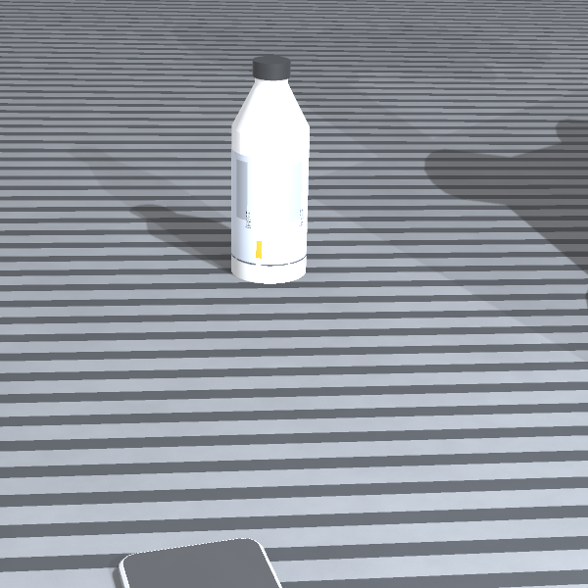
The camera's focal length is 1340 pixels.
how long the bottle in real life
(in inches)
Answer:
roughly 7.1 in
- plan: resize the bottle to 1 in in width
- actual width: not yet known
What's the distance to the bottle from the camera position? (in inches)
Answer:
roughly 41.5 in
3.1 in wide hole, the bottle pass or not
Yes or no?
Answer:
yes
